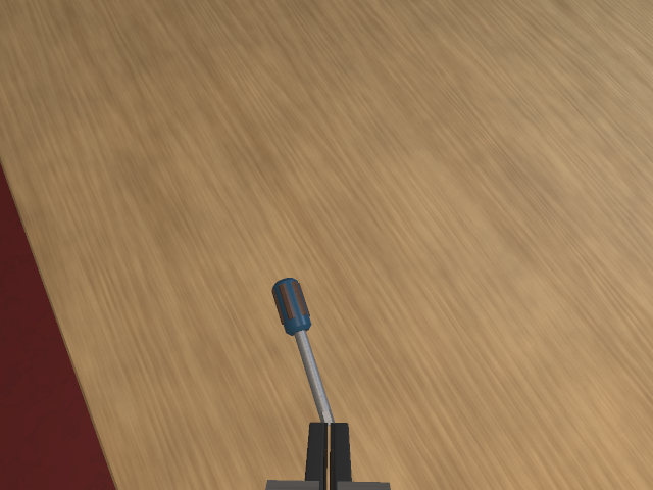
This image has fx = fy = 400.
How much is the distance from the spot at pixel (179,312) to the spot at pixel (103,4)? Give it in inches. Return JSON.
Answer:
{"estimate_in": 14.3}
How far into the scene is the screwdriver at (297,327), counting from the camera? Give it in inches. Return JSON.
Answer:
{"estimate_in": 12}
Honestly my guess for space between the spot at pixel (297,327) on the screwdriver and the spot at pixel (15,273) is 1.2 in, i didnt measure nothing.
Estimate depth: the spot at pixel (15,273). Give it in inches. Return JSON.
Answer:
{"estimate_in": 46.9}
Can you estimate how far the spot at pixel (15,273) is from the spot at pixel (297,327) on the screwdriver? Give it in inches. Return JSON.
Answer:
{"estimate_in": 49.8}
